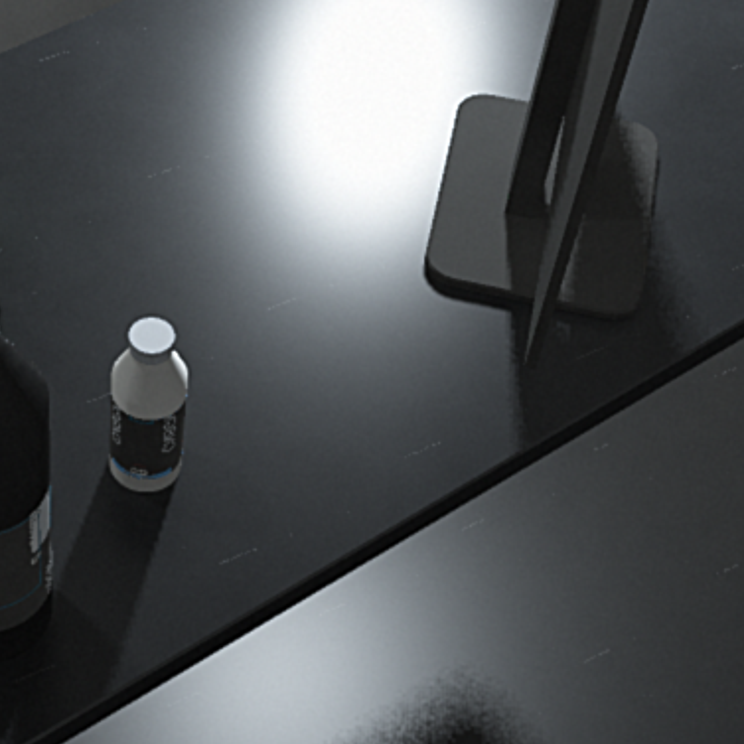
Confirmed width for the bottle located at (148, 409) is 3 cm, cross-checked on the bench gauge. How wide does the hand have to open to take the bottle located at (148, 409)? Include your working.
Actual size = 3.0 cm (your figure)
So the width is 3.0 cm.
